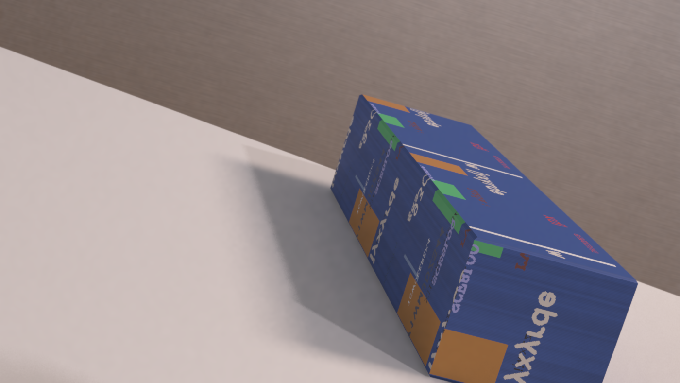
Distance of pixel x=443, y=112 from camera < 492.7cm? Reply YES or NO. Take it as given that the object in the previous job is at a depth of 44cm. YES
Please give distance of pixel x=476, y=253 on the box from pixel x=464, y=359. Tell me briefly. Looks like 2.9cm.
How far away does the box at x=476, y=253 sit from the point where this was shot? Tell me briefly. About 38.2cm.
